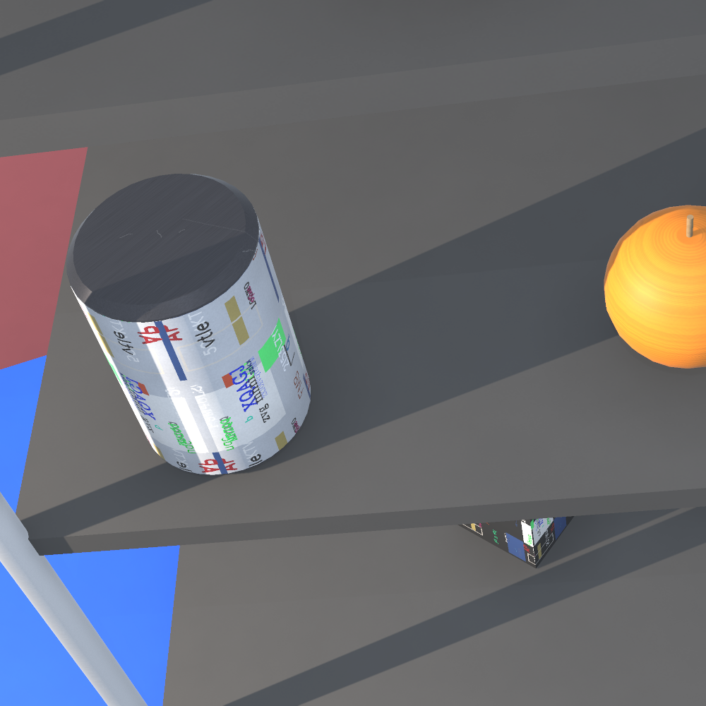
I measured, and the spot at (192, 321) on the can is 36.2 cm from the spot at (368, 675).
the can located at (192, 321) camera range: 54.3 cm
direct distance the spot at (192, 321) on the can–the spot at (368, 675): 36.2 cm
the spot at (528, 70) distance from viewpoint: 40.6 cm
